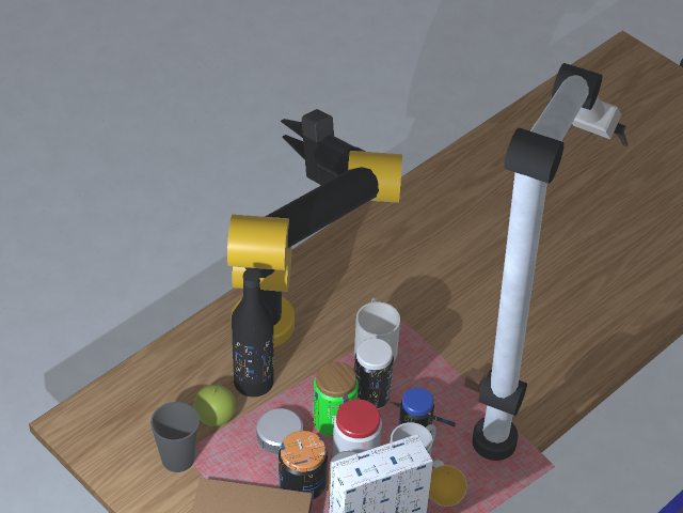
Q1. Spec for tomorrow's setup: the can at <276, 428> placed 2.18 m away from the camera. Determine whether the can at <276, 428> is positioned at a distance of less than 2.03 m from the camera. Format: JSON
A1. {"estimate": false}

